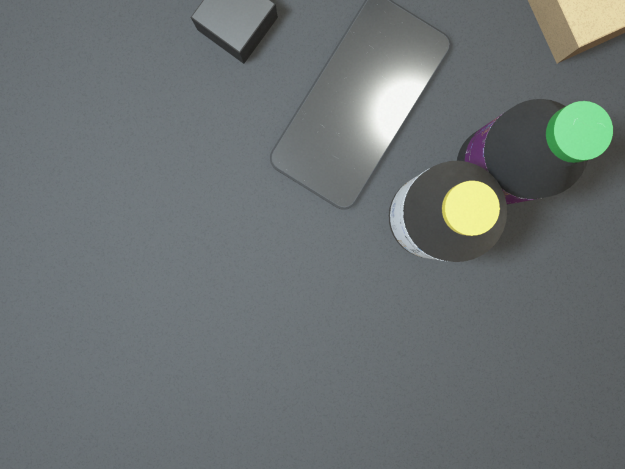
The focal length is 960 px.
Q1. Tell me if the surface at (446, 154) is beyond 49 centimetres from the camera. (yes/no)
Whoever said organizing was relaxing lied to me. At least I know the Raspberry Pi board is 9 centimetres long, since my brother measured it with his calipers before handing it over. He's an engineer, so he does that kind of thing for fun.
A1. Yes.

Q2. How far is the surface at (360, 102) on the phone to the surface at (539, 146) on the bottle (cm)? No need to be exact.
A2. I get 21 centimetres.

